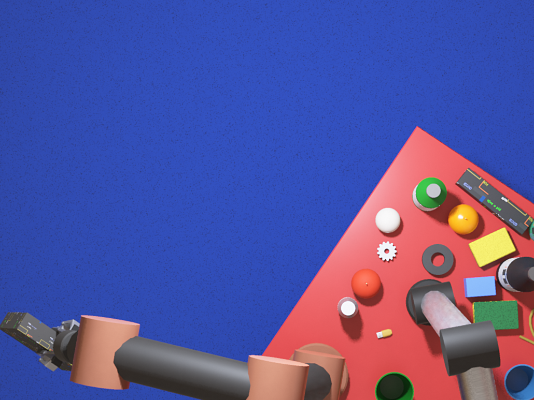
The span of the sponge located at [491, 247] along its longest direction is 0.09m.
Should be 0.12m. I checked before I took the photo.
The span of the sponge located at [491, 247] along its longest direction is 0.12m.
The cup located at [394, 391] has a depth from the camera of 3.22m.
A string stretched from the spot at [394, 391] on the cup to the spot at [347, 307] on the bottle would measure 0.31m.
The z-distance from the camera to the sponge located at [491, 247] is 3.22m.
